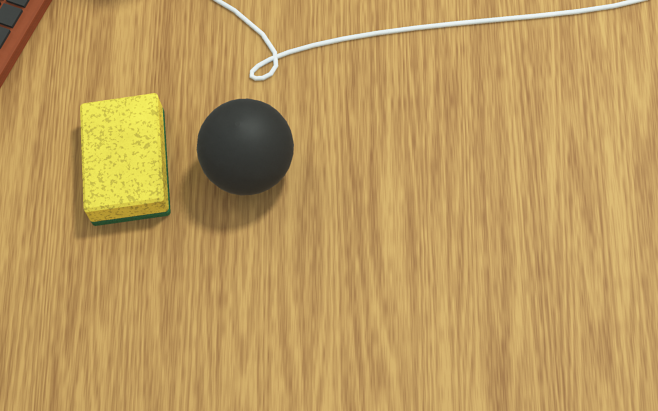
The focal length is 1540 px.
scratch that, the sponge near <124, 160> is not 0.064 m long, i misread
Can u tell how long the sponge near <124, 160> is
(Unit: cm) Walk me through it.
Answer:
Distance: about 108.0 cm
Edges: (120, 98), (127, 221)
Apparent size = sqrt((127 - 120)^2 + (221 - 98)^2) = 123 px
True size = distance * apparent size / focal length = 108.0 * 123 / 1540 = 8.6 cm
